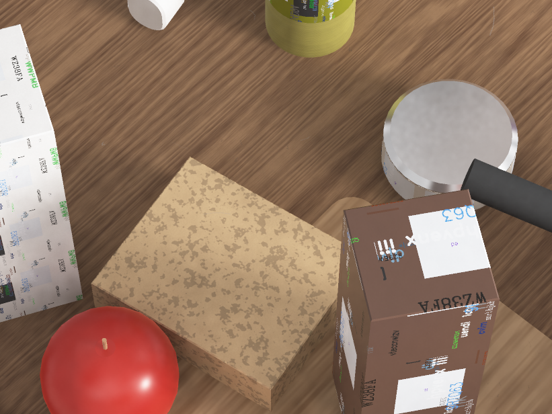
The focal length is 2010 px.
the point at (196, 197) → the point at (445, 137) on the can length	16cm
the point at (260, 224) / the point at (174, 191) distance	6cm
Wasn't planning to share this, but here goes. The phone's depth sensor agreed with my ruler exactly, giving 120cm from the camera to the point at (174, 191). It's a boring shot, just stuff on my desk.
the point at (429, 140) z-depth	122cm
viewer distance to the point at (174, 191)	120cm
